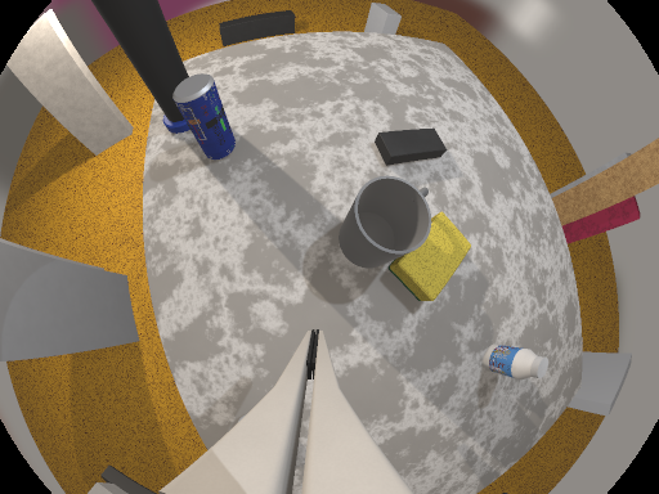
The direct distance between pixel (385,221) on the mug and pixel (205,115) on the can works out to 10.8 inches.
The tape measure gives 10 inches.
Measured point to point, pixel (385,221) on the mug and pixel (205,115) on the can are 10 inches apart.
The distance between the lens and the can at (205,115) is 7.9 inches.
